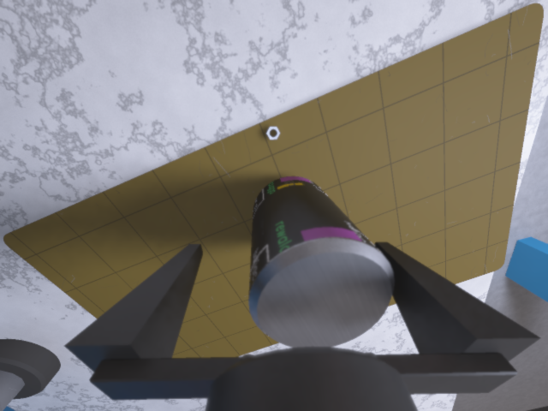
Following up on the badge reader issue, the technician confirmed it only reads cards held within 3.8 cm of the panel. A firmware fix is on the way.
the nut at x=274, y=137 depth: 15.9 cm
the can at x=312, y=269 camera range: 8.3 cm
